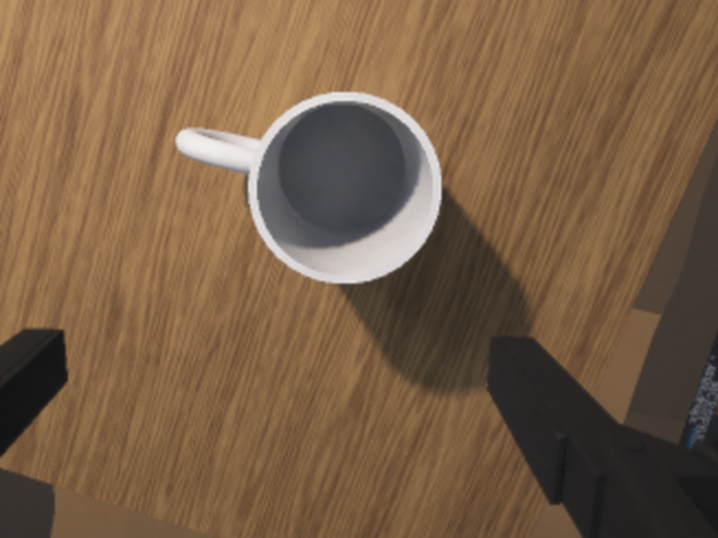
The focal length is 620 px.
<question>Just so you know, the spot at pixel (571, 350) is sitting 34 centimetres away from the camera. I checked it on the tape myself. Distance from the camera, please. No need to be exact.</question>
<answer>34 centimetres.</answer>
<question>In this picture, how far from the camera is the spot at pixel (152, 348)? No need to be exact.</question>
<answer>33 centimetres.</answer>
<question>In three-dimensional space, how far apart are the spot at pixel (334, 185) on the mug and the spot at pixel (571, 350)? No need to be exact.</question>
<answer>15 centimetres.</answer>
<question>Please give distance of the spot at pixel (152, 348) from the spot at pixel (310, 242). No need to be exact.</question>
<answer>12 centimetres.</answer>
